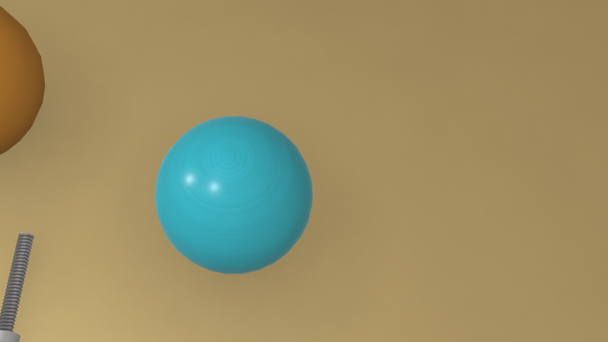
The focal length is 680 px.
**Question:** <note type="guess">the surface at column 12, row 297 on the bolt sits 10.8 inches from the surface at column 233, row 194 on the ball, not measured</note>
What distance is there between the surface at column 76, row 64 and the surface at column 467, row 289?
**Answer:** ~7.7 inches.

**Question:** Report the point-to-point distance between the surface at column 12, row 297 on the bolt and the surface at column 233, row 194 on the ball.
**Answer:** ~3.9 inches.

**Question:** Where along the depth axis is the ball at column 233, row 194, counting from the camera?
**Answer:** ~8.6 inches.

